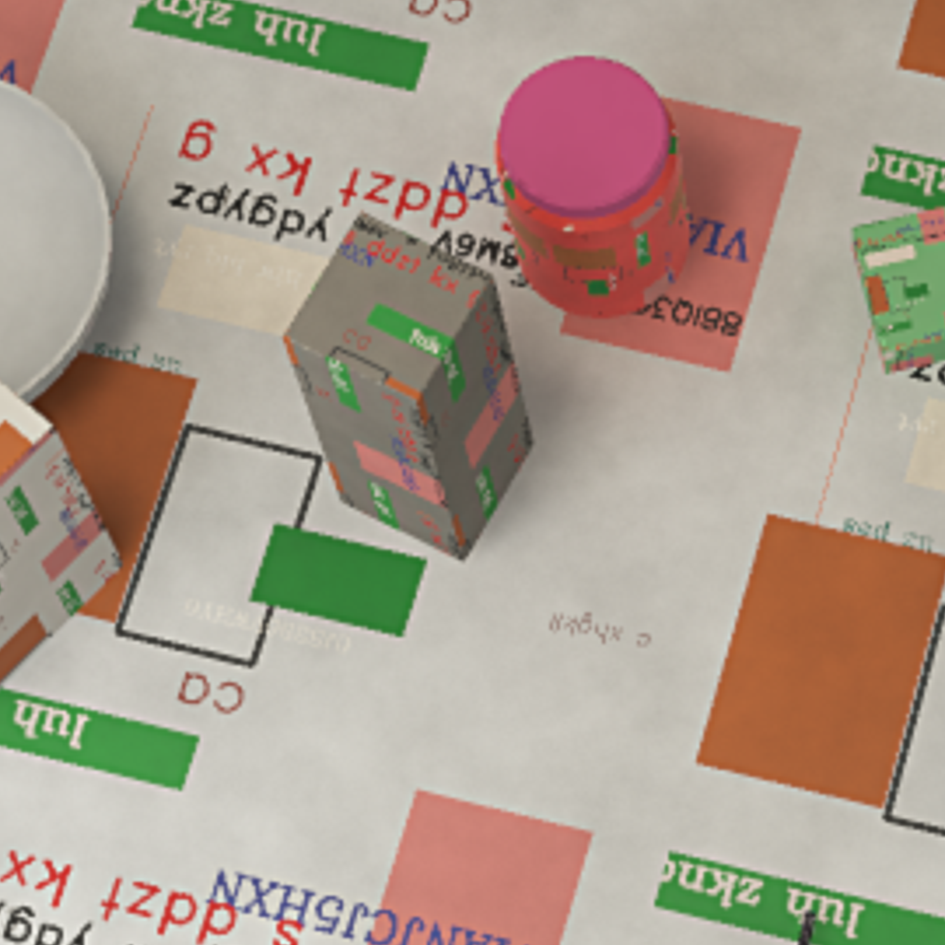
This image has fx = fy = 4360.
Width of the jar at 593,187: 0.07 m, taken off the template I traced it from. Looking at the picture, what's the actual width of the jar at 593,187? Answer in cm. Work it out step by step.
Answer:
Physical size = 7.0 cm, as given
Answer: 7.0 cm
